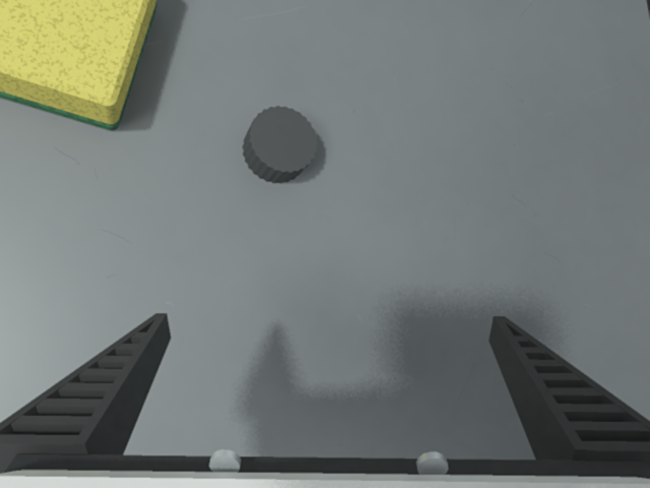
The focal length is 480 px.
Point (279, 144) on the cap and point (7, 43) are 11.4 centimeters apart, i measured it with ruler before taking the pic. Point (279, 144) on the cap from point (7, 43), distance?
11.4 centimeters
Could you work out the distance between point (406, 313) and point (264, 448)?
9.7 centimeters
